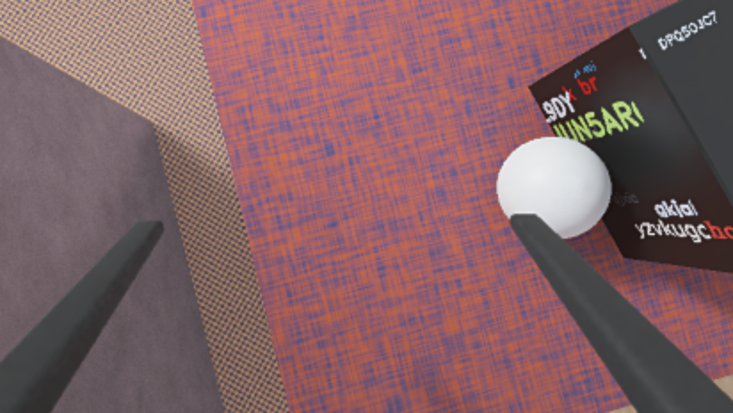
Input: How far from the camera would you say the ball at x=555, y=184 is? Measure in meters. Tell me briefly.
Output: 0.163 metres, roughly.
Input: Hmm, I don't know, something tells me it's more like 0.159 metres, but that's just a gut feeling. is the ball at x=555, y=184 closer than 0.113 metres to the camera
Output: no
